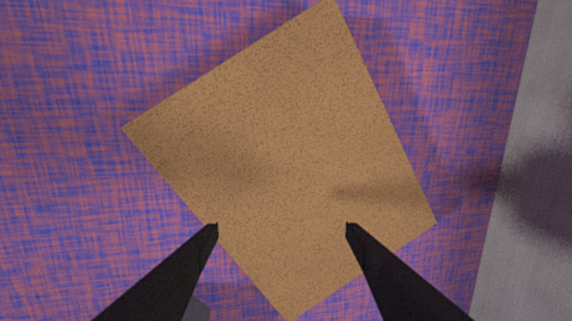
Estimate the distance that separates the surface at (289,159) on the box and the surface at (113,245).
18.6 centimetres
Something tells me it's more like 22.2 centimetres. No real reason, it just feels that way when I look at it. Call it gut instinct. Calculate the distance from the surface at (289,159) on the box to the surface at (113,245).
18.6 centimetres
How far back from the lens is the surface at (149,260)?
24.1 centimetres
